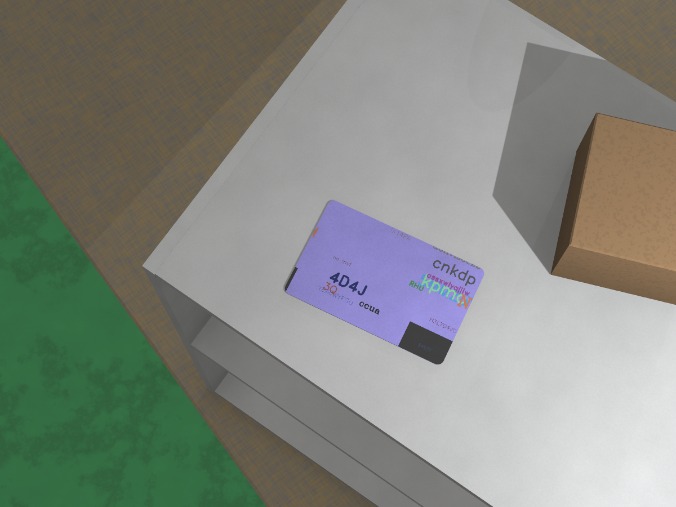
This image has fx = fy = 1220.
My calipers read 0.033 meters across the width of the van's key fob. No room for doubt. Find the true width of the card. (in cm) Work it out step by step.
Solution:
Distance from the camera ≈ 60.3 cm
Edges: (361, 329), (406, 234)
Span in pixels = √((406 - 361)² + (329 - 234)²) = 105 px
Physical span = distance from the camera × span in pixels / focal length = 60.3 × 105 / 1220 = 5.2 cm
